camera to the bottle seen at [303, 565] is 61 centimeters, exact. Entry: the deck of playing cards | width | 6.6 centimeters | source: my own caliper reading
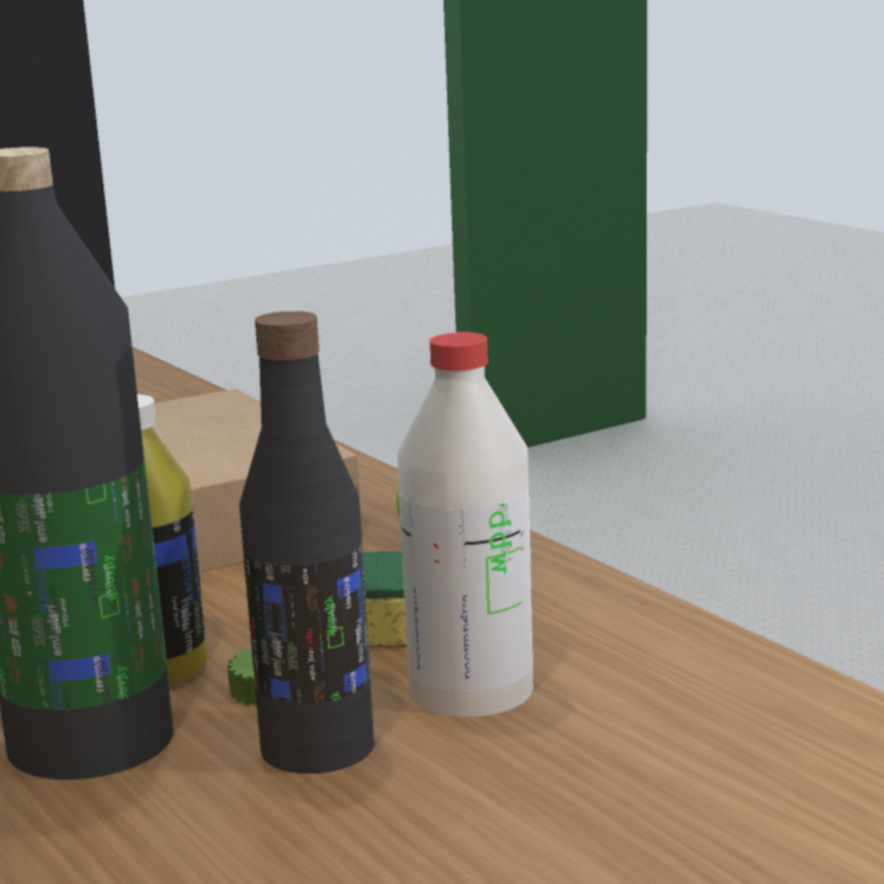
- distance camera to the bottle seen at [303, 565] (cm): 61
